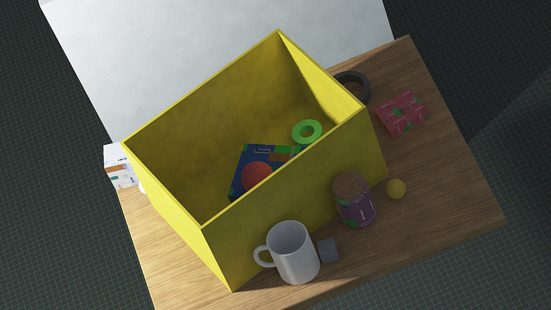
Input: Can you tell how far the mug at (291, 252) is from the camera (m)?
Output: 3.43 metres
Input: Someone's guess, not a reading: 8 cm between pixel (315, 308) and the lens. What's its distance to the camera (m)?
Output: 4.46 metres
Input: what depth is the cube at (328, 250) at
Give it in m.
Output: 3.37 metres
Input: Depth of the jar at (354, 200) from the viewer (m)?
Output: 3.35 metres
